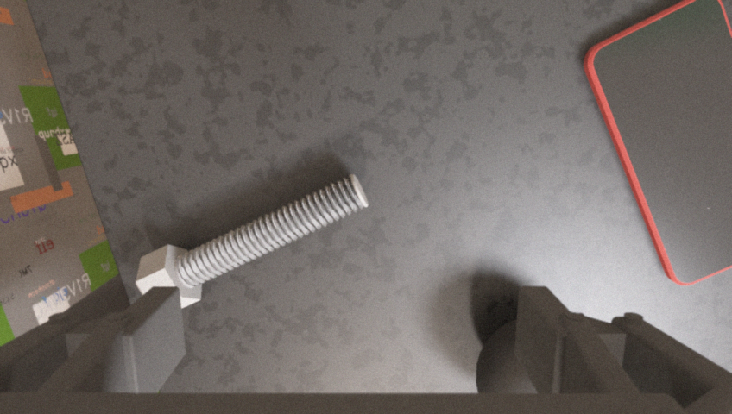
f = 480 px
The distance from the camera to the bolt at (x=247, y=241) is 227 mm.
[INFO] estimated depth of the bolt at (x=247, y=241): 227 mm.
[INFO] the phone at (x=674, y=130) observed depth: 226 mm.
